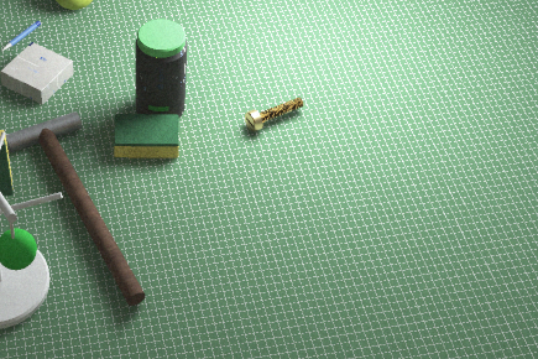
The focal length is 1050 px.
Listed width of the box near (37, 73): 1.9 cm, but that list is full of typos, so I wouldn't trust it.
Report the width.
8.4 cm.

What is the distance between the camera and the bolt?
153.5 cm.

